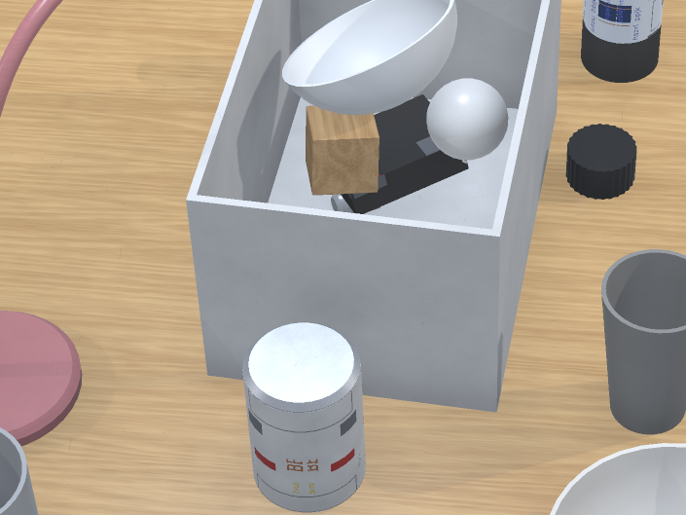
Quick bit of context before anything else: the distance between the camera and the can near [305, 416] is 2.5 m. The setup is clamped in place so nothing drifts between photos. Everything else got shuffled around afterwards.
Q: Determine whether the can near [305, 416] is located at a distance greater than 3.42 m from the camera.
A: No
